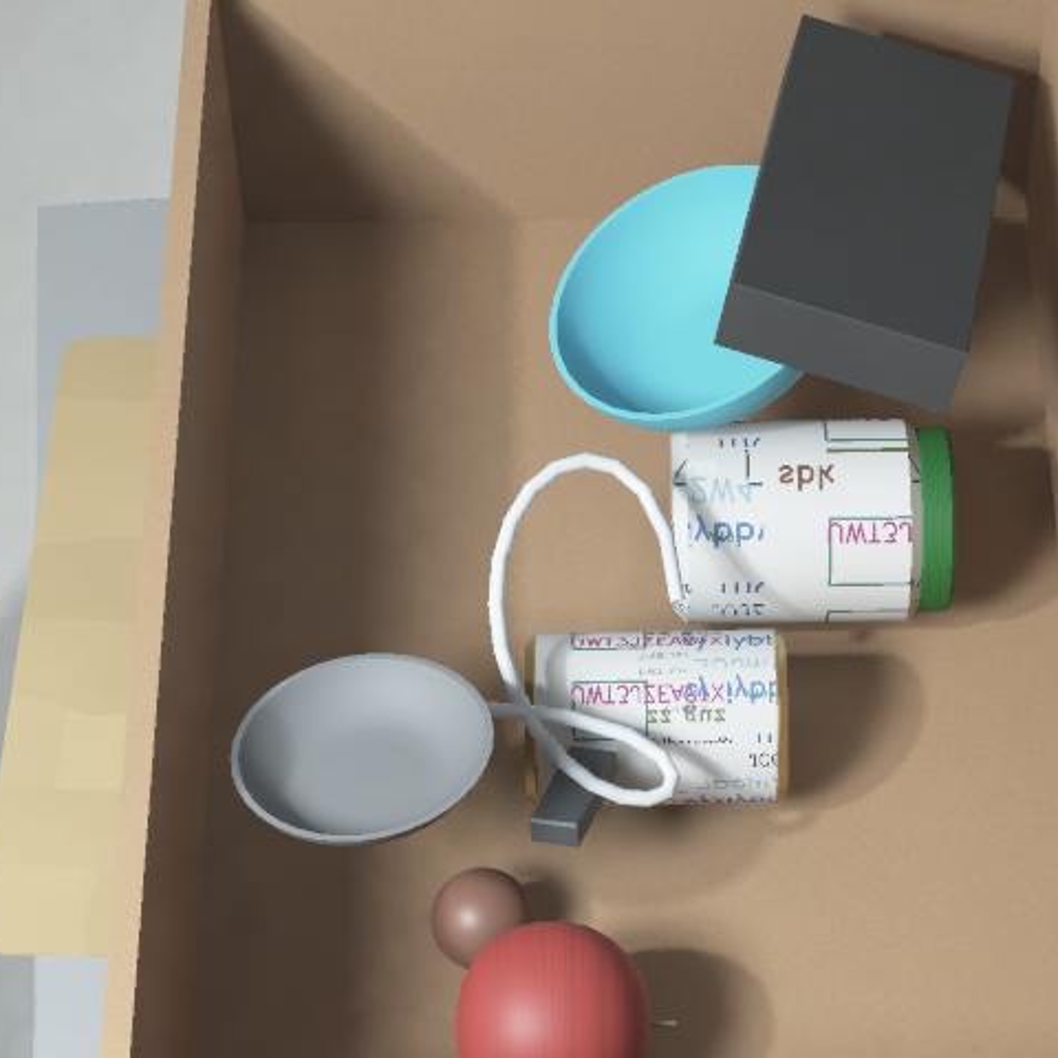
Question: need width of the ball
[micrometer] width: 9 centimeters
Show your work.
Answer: True size = 9.0 cm (your figure)
So the width is 9.0 cm.
